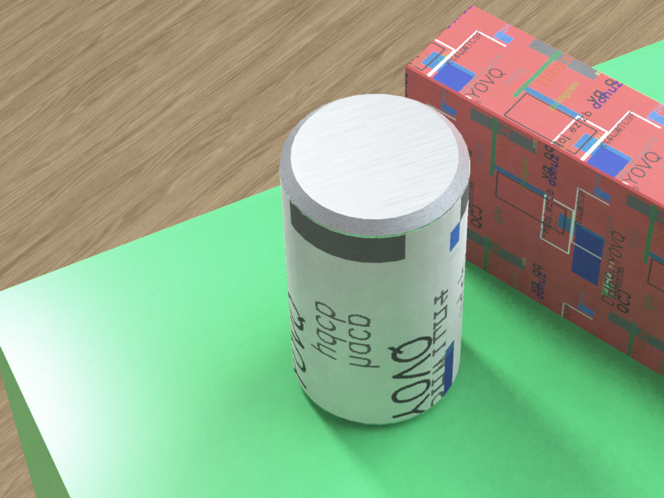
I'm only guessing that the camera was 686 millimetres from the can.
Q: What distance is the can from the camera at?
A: Close to 622 millimetres.
